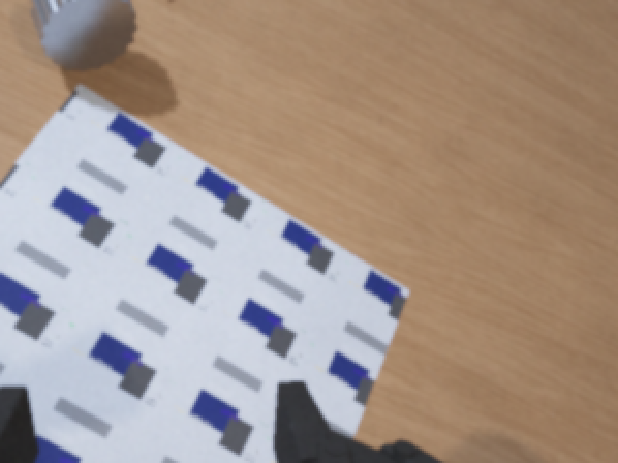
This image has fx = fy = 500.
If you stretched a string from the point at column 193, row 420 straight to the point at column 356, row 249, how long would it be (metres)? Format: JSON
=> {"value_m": 0.134}
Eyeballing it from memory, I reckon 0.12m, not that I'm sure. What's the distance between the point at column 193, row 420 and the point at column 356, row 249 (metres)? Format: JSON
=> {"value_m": 0.134}
